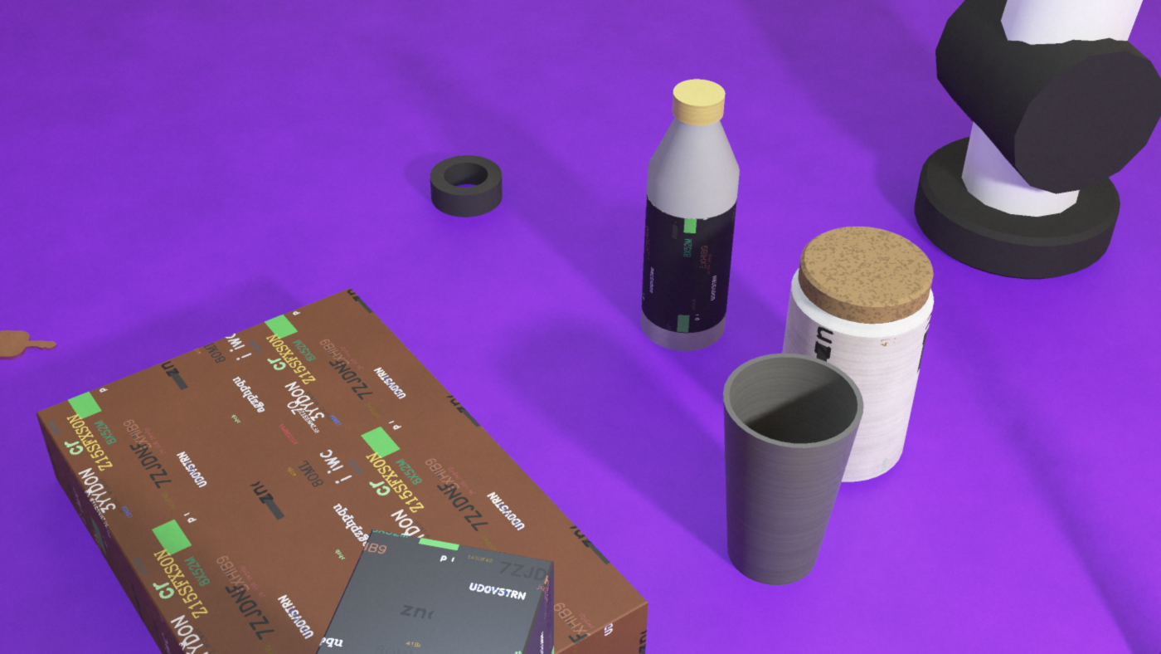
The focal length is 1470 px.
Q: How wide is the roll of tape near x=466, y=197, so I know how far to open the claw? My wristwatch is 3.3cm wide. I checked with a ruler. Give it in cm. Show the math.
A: Depth ≈ 104.5 cm
Edge pixels: (430, 186), (502, 186)
Size in the image = 502 − 430 = 72 px
True size = depth × size in the image / focal length = 104.5 × 72 / 1470 = 5.1 cm
